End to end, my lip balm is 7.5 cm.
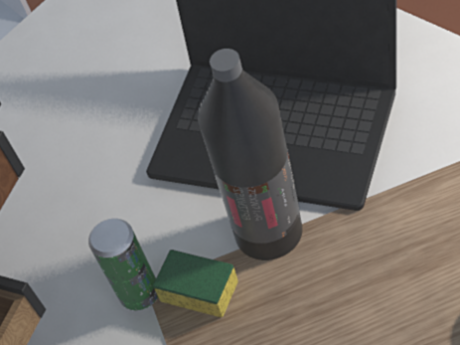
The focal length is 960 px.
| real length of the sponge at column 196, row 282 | 9.4 cm |
